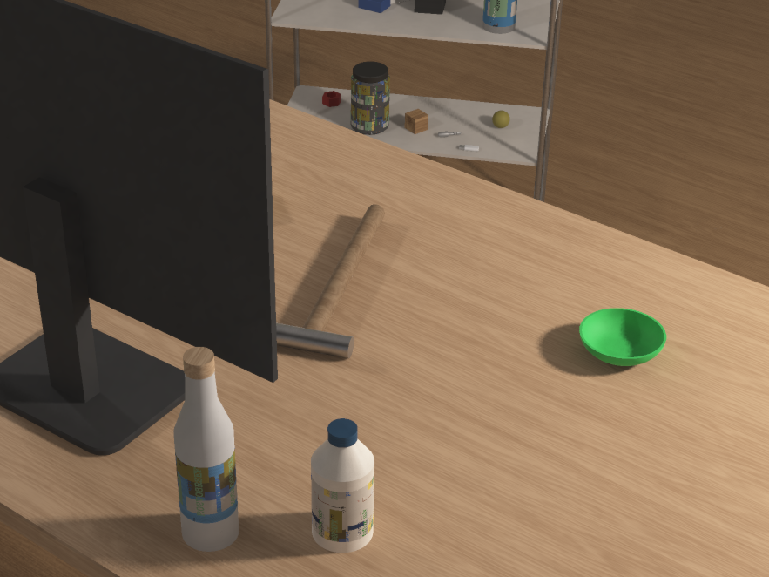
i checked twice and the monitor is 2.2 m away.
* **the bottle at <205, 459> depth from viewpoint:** 2.06 m
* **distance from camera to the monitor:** 2.2 m
